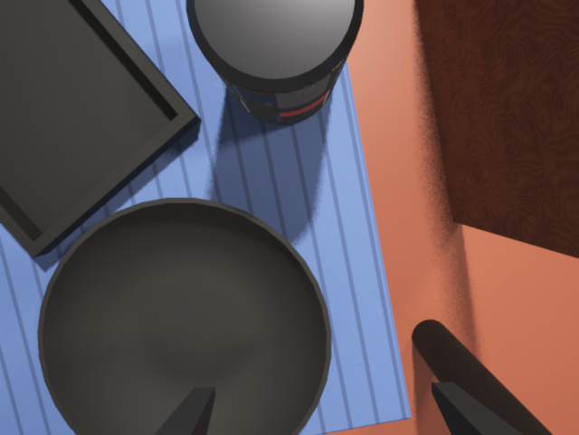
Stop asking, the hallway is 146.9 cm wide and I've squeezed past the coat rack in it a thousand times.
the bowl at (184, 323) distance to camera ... 29.7 cm
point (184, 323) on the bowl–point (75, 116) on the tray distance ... 14.8 cm
